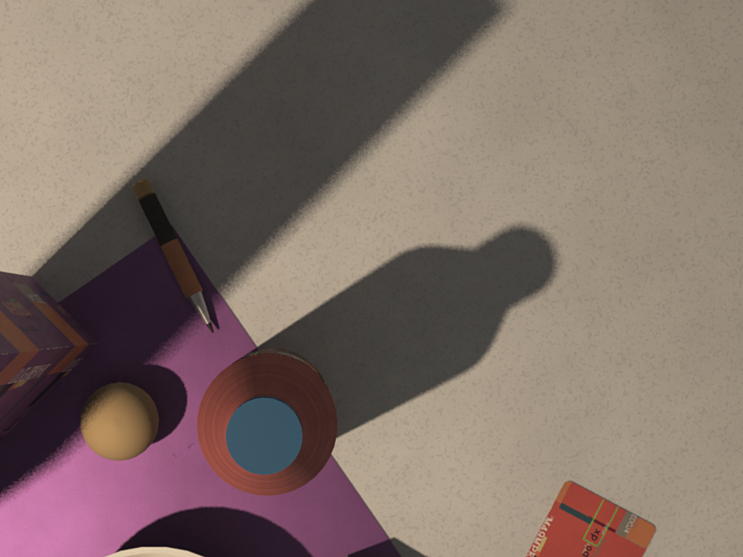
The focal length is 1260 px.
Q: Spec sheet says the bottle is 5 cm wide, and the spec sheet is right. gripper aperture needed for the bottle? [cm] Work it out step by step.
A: True size ≈ 5.0 cm (as stated)
No estimate is needed, so the answer is 5.0 cm.
